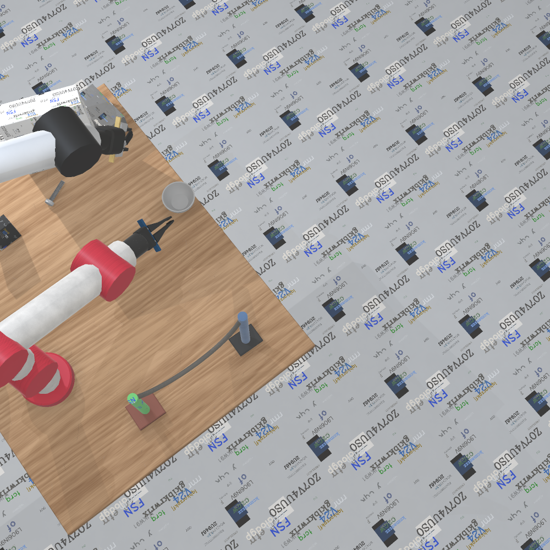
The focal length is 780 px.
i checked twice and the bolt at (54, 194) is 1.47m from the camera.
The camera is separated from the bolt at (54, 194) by 1.47m.
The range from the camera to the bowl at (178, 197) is 1.48m.
